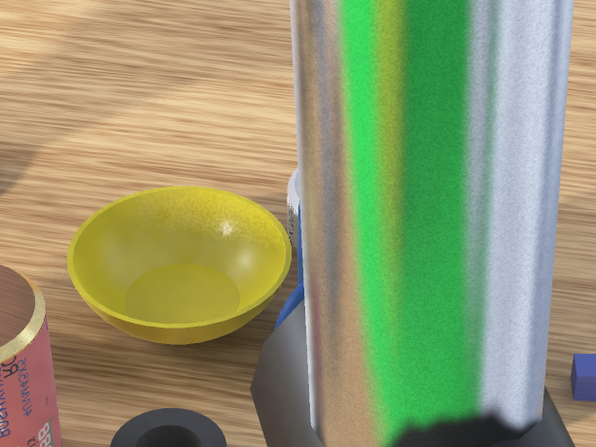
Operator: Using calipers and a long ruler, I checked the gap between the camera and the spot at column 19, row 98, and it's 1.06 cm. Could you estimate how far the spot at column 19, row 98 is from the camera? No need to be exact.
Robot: Roughly 1.06 meters. The 1.06 cm figure must have the wrong number or unit.
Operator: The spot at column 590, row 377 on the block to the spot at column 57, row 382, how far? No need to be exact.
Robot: about 0.27 meters
